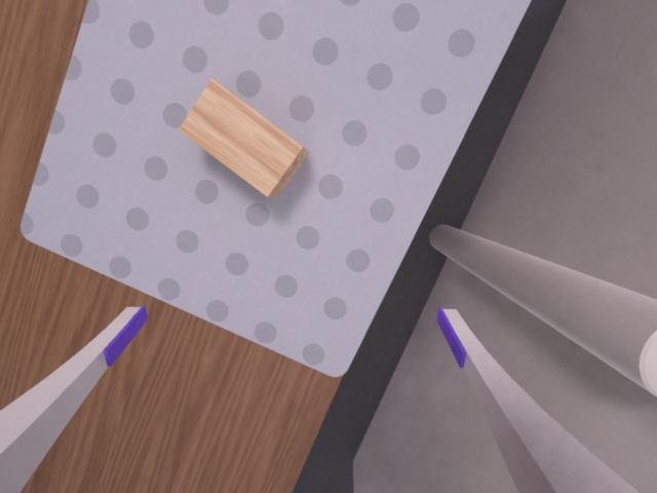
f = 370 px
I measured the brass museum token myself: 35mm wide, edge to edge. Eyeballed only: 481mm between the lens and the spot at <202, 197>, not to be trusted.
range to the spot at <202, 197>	369mm
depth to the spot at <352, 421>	1387mm
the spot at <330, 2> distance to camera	336mm
